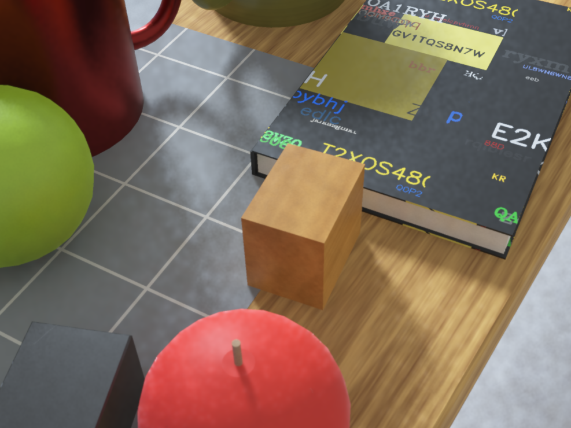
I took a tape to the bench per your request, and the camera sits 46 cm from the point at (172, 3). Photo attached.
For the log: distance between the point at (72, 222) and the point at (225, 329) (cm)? 12.3 cm
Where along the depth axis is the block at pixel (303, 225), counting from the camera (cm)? 33.2 cm
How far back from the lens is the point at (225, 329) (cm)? 27.1 cm
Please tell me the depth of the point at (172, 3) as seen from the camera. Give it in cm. 46 cm
